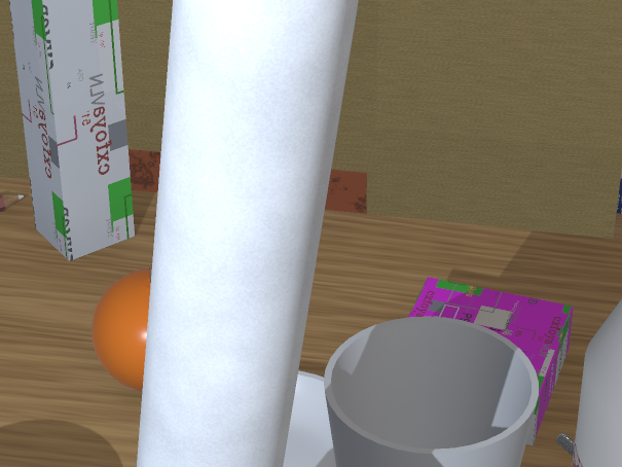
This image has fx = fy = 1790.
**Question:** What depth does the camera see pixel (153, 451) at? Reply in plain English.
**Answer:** I'd estimate 525 mm.

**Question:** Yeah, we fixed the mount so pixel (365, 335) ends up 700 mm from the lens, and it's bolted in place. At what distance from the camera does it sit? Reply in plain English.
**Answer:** It's 700 mm away.

